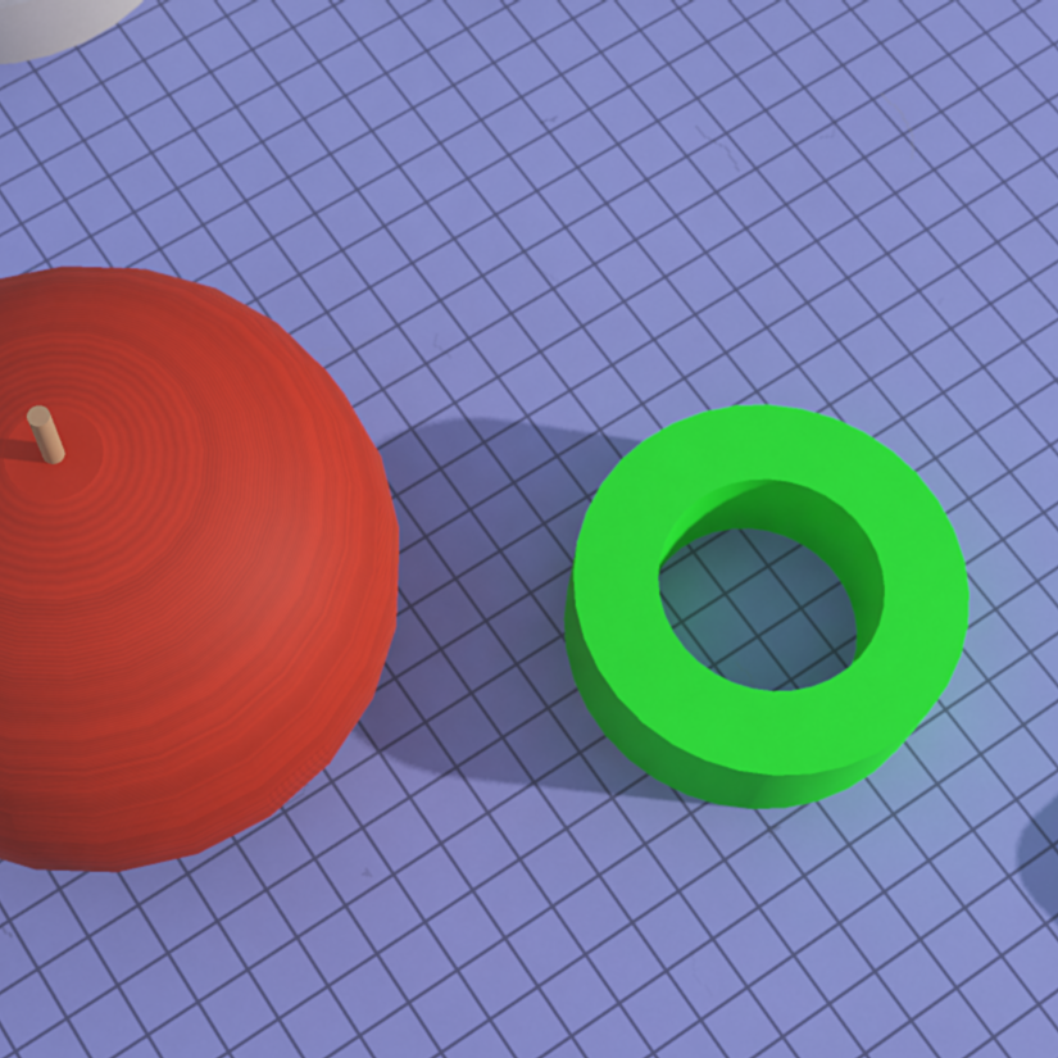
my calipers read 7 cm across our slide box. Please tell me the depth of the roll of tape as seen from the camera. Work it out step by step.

Actual size ≈ 5.5 cm
Edges: (602, 486), (919, 724)
Size in pixels = √((919 - 602)² + (724 - 486)²) = 396 px
Focal length ≈ 2010 px
Distance = focal length × actual size / size in pixels = 2010 × 5.5 / 396 = 27.9 cm
